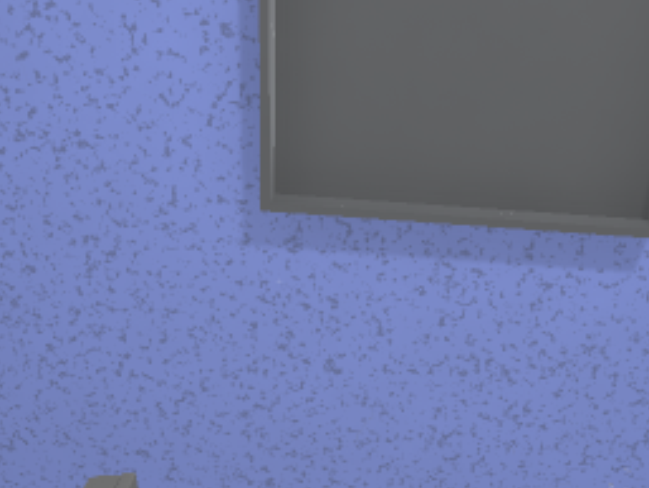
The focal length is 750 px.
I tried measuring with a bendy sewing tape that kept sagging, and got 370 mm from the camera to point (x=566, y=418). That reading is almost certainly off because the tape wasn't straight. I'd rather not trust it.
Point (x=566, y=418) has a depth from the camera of 450 mm.
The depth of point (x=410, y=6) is 375 mm.
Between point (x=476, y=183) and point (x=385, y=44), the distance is 85 mm.
